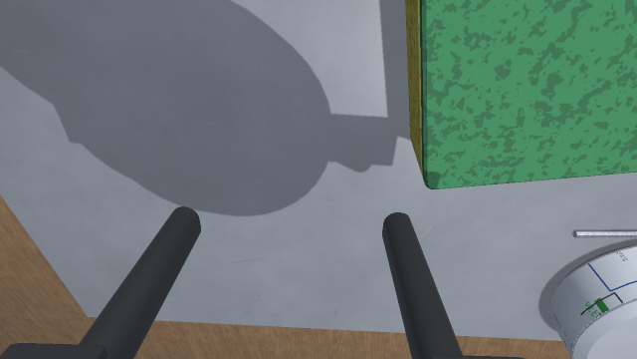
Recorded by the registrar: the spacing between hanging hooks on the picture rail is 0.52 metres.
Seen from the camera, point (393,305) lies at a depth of 0.212 metres.
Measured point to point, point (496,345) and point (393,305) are 1.671 metres apart.
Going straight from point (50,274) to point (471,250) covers 2.034 metres.
